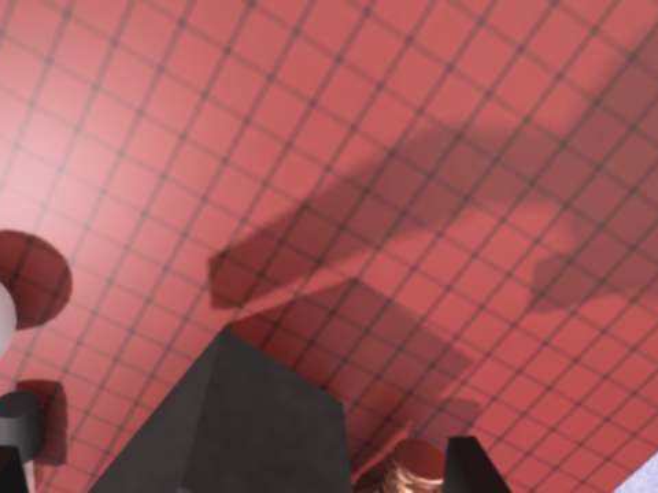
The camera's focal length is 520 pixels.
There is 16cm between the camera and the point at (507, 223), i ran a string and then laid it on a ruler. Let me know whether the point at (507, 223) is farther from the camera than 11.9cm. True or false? true
